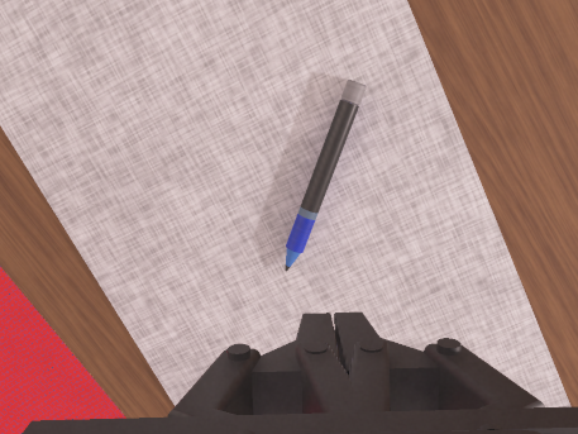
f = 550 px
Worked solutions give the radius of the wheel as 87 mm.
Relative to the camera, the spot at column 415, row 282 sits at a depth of 375 mm.
